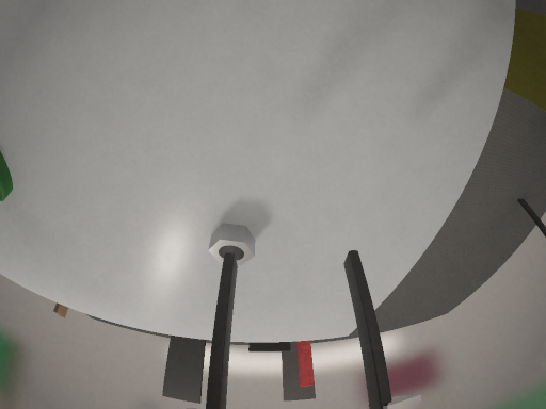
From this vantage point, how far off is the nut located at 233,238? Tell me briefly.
161 mm.
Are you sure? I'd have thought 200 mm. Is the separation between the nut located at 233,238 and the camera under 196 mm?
yes
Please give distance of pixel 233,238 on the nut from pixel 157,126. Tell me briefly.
Estimated: 94 mm.
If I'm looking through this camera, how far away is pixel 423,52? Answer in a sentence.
It's 85 mm away.
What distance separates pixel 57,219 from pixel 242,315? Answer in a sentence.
My estimate is 288 mm.
